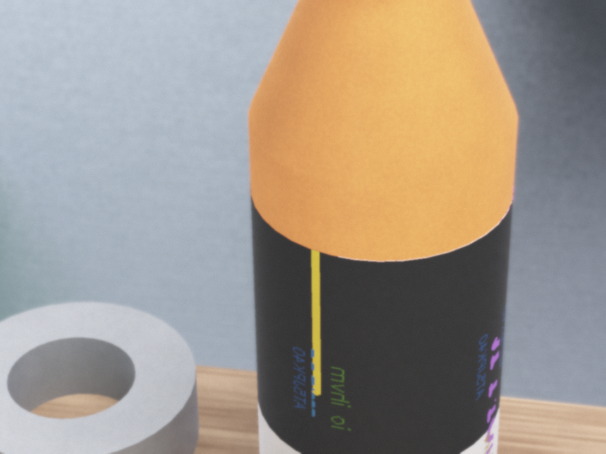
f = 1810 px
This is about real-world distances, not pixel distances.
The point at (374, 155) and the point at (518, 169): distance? ~176.5 centimeters
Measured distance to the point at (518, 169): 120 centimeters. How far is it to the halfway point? That would be 60 centimeters.
